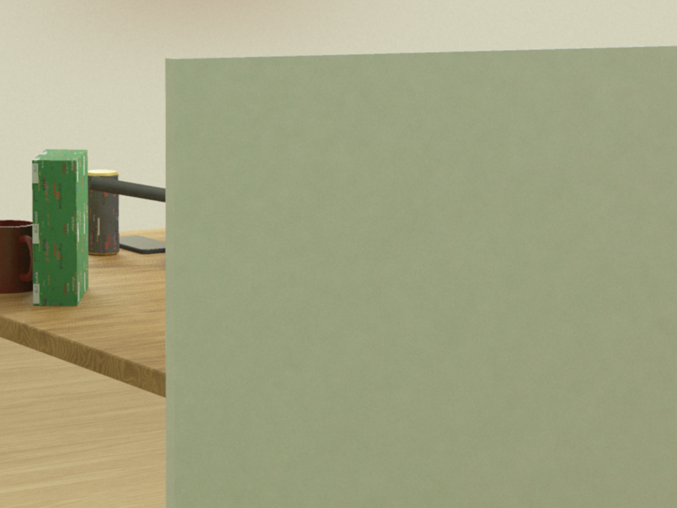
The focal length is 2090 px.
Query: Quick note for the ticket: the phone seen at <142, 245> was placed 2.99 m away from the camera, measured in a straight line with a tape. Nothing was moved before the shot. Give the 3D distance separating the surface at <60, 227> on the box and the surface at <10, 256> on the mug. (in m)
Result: 0.13 m.
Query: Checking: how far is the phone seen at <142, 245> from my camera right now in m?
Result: 2.99 m.
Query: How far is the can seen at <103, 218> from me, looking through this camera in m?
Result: 2.92 m.
